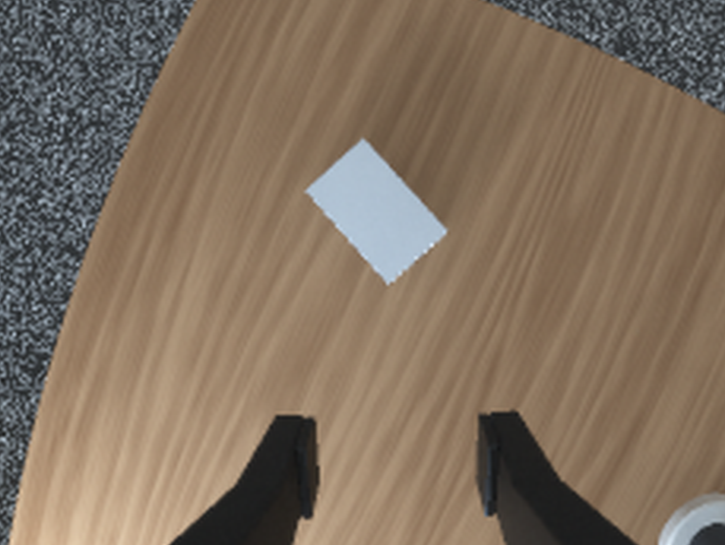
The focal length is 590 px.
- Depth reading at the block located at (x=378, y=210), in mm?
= 413
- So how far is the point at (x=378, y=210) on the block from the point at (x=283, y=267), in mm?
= 107
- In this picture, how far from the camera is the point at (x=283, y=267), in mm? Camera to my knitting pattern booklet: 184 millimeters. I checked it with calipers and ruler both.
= 478
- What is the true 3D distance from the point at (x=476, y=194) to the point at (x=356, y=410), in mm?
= 197
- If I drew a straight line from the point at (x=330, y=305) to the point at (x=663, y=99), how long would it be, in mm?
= 325
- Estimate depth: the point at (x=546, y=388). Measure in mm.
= 453
